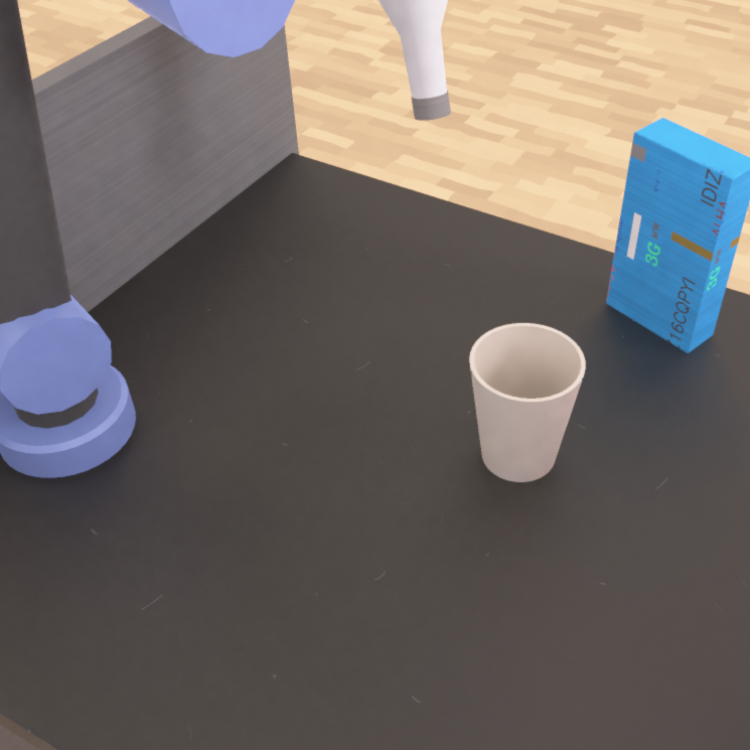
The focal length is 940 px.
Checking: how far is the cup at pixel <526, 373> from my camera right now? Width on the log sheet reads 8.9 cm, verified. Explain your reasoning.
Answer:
Real size = 8.9 cm (given)
Edge pixels: (473, 385), (569, 417)
Size in the image = √((569 - 473)² + (417 - 385)²) = 101 px
Distance from the camera = focal length × real size / size in the image = 940 × 8.9 / 101 = 82.8 cm
